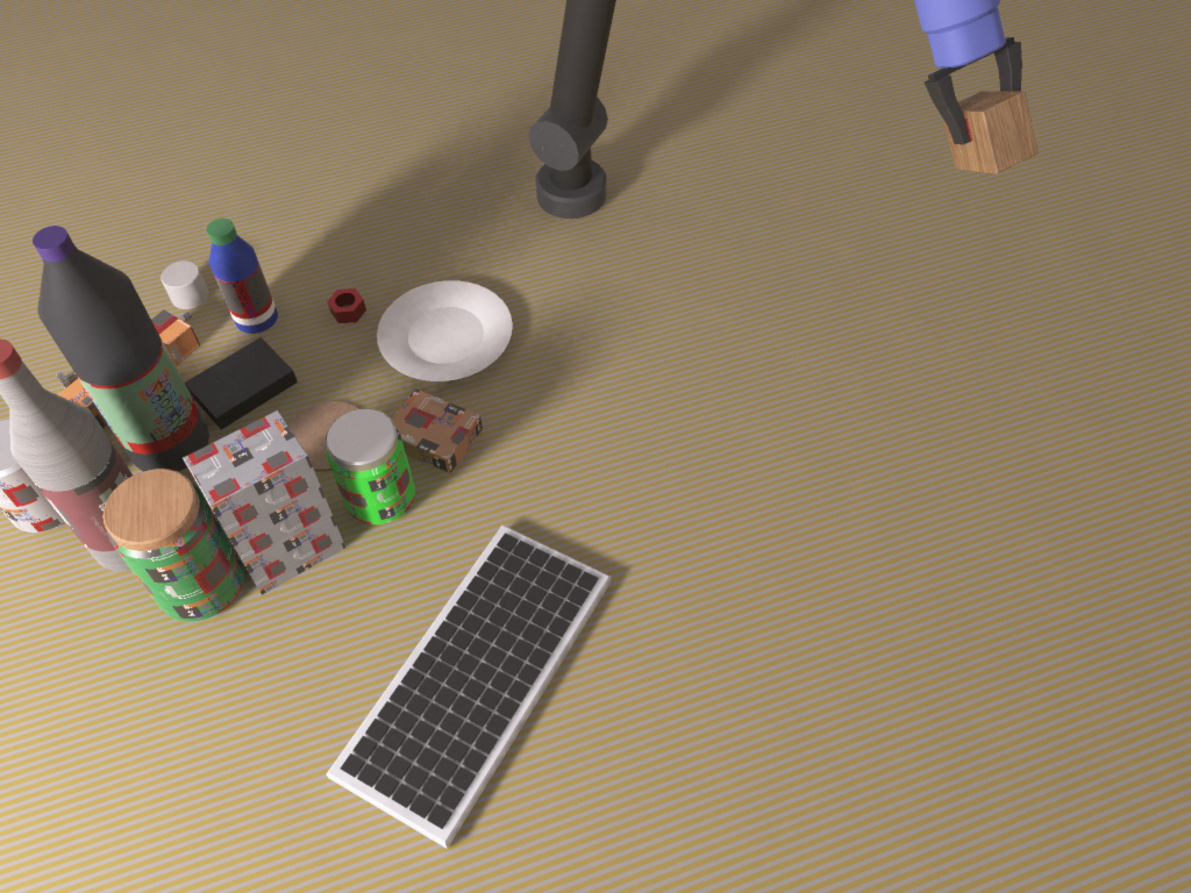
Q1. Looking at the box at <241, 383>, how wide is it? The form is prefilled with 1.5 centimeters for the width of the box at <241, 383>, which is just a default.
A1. About 10.3 centimeters.

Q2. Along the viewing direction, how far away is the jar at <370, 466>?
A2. About 104.4 centimeters.

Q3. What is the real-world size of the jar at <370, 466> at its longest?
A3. About 12.5 centimeters.

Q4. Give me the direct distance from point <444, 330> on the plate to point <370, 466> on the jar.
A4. About 29.1 centimeters.

